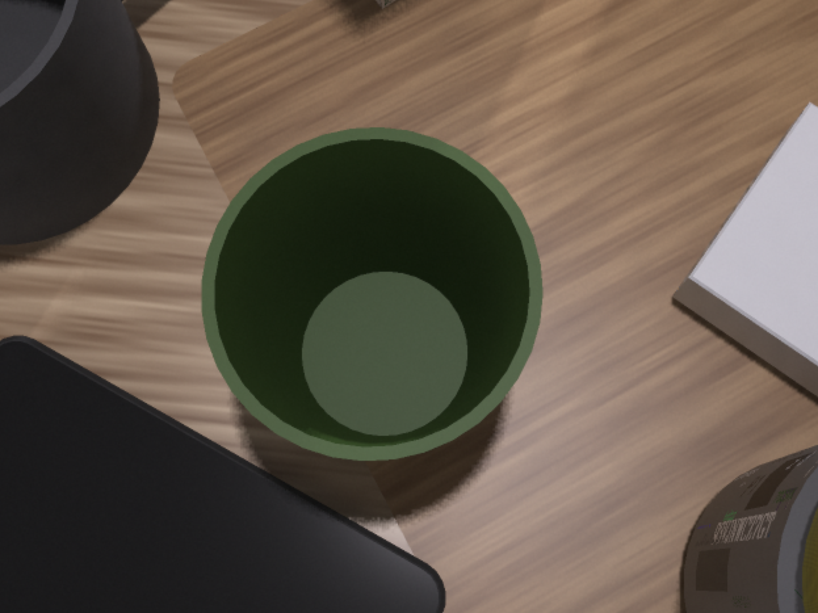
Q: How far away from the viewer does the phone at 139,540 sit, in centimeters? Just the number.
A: 33.2
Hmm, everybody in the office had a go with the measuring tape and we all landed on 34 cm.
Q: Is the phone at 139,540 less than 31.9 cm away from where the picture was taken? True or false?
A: False.
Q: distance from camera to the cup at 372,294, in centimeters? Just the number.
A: 36.5
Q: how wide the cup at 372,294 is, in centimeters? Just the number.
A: 7.9
